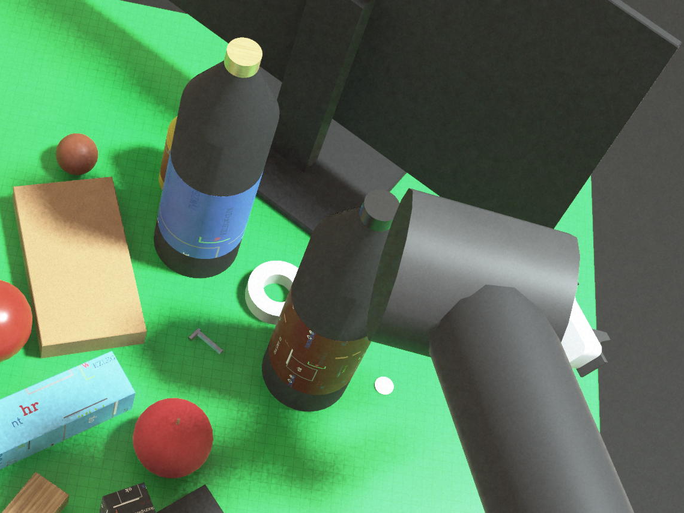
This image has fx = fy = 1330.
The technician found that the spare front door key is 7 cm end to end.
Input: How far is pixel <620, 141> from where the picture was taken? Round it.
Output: Approx. 264 cm
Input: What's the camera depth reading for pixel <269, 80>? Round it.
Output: Approx. 148 cm
